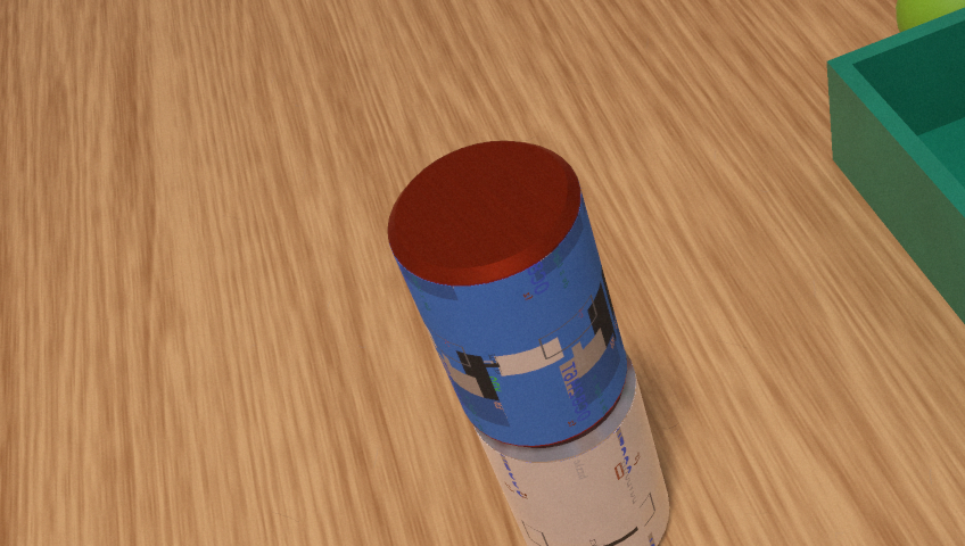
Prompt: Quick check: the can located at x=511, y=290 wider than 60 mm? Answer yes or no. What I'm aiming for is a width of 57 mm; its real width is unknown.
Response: yes

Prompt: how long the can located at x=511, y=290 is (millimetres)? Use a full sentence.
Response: Along its longest axis, the can located at x=511, y=290 measures 125 mm.

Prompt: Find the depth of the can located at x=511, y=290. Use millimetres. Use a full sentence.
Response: Along the camera's viewing axis, the can located at x=511, y=290 is 425 mm out.

